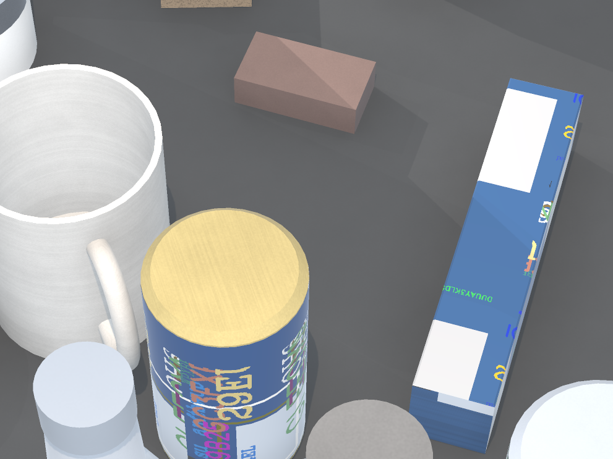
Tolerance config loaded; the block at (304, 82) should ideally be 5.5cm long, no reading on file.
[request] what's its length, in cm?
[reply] 6.7
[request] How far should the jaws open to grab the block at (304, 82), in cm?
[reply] 3.8
